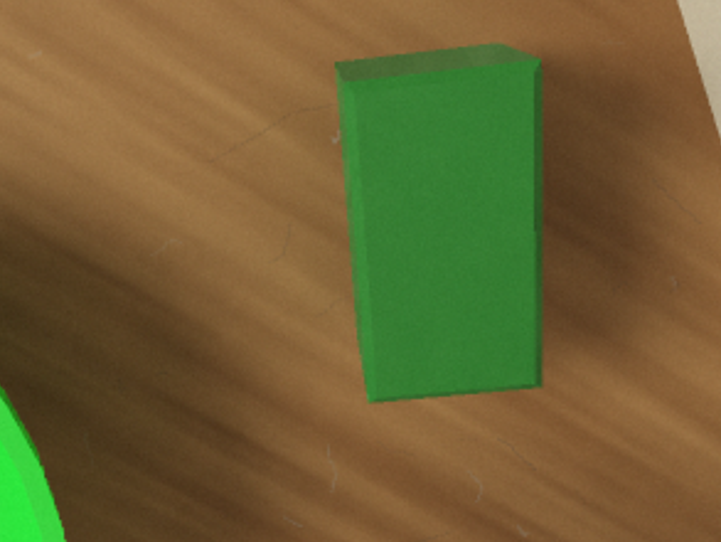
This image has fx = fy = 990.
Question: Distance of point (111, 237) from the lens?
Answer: 5.7 inches.

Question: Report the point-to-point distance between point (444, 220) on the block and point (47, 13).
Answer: 2.4 inches.

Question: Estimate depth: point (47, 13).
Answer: 5.4 inches.

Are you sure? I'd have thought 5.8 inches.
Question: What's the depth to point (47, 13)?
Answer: 5.4 inches.

